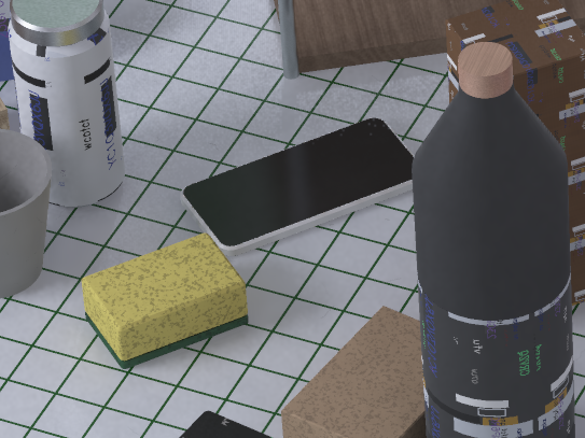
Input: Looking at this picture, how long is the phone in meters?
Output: 0.15 meters
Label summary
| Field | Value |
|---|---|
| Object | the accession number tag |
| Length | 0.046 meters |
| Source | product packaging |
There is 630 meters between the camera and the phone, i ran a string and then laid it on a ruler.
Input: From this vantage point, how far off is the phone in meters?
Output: About 3.28 meters, going by the photo. Is 630 meters a typo?
